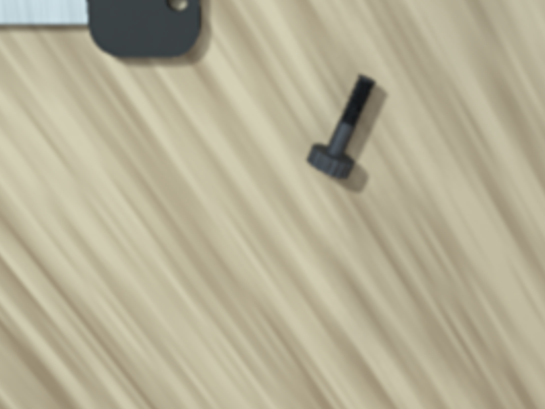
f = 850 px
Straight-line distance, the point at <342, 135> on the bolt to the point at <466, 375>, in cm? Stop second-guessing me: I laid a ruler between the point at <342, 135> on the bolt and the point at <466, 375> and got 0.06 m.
6

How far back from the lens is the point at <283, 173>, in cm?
16.1

